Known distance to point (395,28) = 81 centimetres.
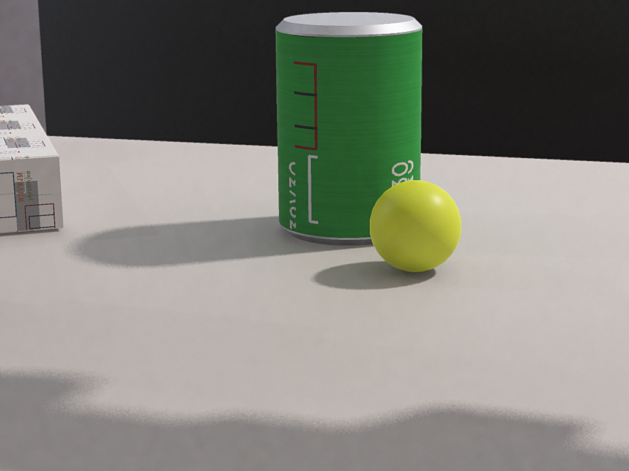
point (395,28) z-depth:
81 centimetres.
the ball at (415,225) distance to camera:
75 centimetres.
